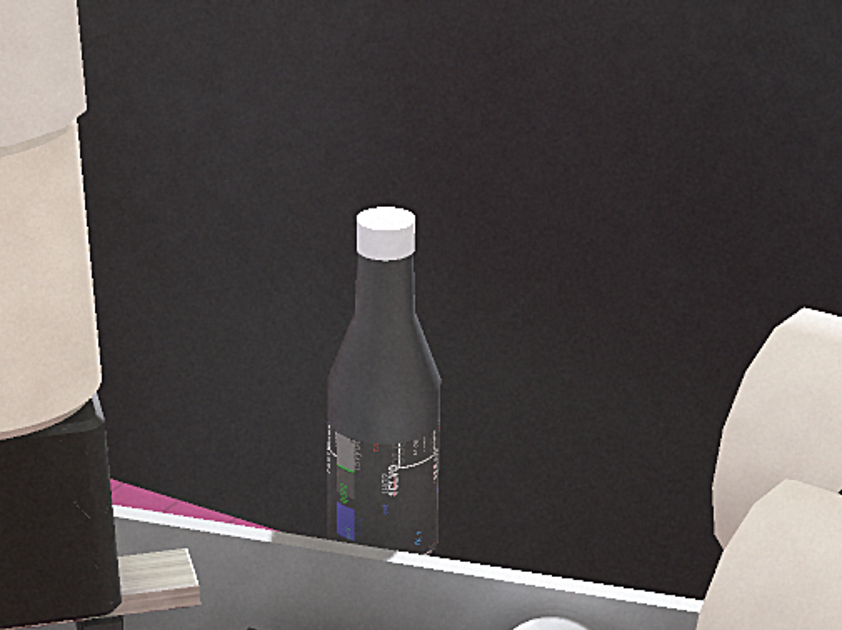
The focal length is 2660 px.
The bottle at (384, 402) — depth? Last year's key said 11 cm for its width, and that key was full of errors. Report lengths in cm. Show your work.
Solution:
Real size ≈ 5.8 cm
Opposite edges: (329, 381), (439, 381)
Size in pixels = 439 - 329 = 110 px
Depth = focal length × real size / size in pixels = 2660 × 5.8 / 110 = 140.3 cm
